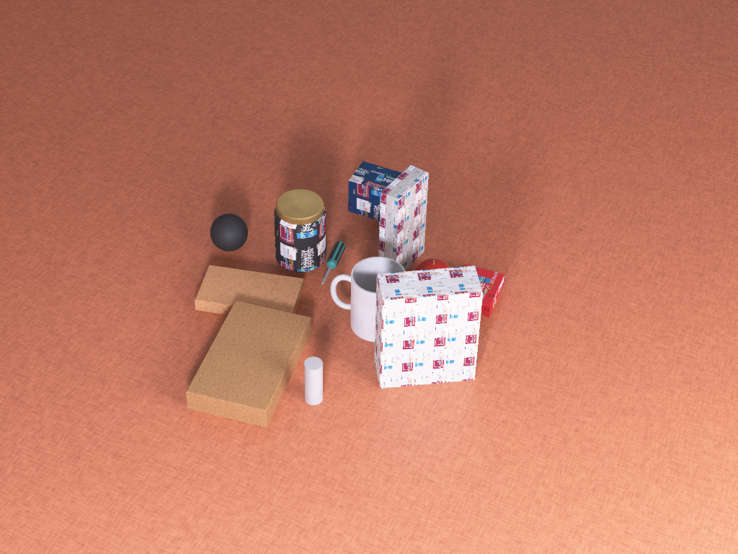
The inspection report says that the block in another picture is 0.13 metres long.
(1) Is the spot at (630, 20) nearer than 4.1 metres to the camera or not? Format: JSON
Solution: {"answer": true}
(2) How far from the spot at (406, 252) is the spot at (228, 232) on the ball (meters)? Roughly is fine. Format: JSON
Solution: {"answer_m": 0.3}
